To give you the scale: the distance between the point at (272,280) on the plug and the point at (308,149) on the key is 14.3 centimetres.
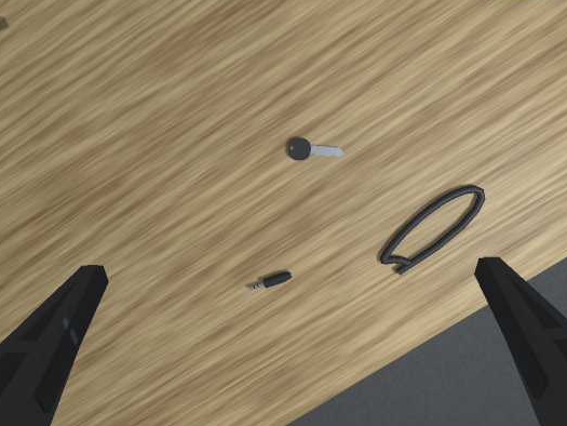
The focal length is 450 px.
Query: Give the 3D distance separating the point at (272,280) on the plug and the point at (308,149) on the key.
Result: 14.3 centimetres
